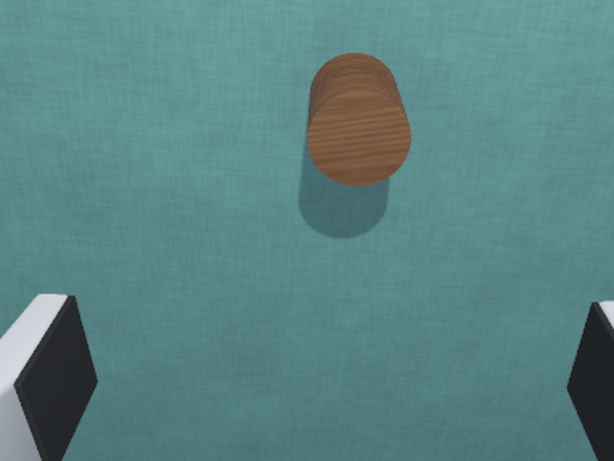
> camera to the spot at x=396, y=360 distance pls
Close to 44.2cm.
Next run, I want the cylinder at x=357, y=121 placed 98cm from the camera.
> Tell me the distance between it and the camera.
It's roughly 27.6cm from the lens.
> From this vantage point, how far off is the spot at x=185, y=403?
It's 47.1cm away.
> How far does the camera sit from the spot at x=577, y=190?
I'd say 36cm.
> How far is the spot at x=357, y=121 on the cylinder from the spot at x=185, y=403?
About 29.4cm.
